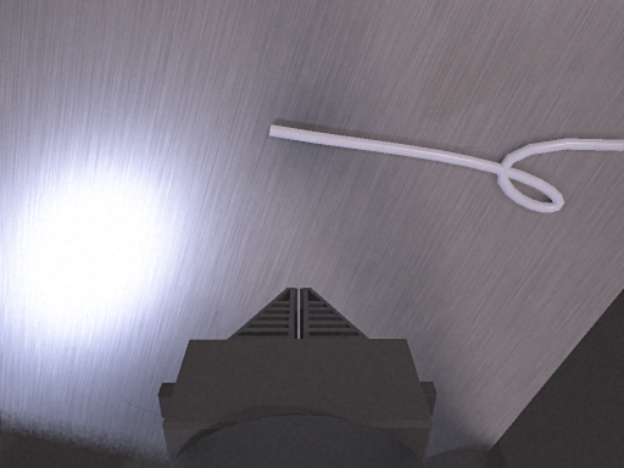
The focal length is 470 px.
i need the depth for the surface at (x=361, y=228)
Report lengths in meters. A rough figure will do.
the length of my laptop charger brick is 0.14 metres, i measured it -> 0.28
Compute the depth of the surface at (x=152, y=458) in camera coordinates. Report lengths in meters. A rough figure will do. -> 0.38
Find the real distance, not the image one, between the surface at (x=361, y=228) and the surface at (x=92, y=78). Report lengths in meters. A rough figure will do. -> 0.17
